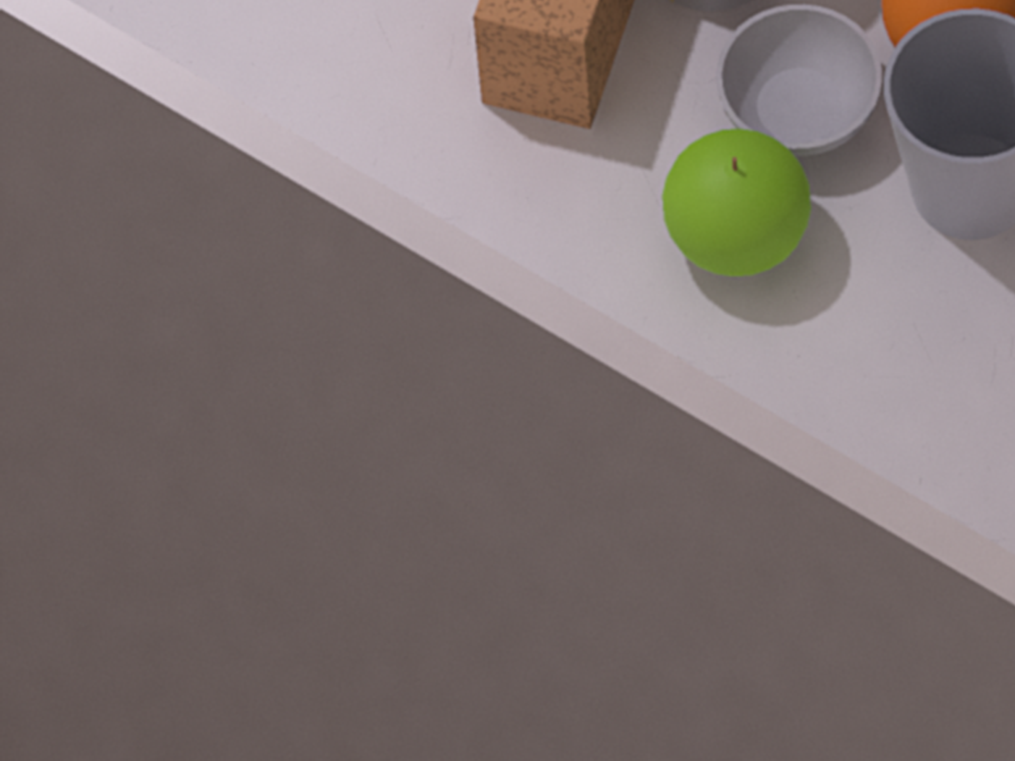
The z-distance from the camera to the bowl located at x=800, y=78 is 4.11 meters.
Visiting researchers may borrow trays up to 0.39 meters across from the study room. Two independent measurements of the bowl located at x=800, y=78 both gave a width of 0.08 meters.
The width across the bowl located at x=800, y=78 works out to 0.08 meters.
